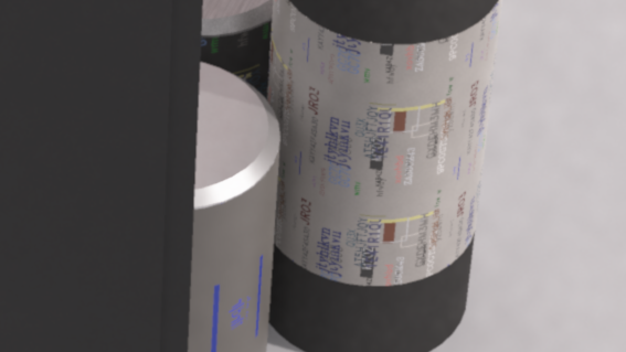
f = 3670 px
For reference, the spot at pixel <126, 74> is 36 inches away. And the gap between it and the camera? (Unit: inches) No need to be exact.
36 inches
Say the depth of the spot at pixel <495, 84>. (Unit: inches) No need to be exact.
approximately 75 inches
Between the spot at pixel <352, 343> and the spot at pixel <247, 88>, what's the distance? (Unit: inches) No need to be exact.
approximately 6 inches
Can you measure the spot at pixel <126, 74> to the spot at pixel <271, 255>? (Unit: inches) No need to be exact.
approximately 30 inches
